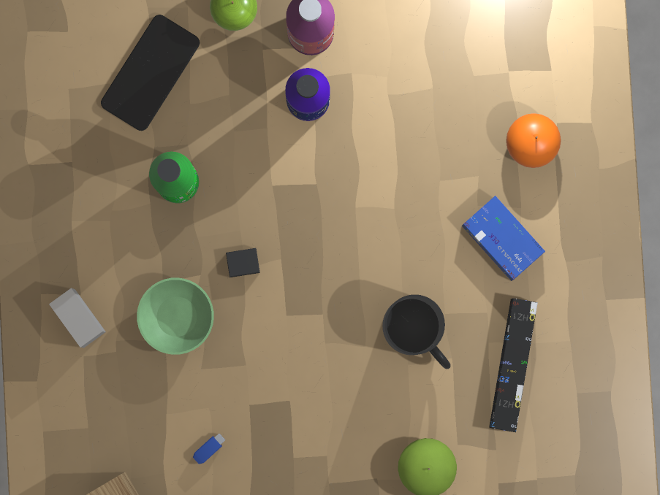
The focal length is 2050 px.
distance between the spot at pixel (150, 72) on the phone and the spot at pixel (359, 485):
0.66 m
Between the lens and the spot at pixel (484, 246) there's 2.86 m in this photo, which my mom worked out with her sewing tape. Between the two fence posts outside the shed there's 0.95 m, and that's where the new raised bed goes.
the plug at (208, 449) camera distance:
2.86 m
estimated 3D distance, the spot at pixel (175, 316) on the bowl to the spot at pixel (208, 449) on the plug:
0.19 m
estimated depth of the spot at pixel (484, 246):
2.86 m
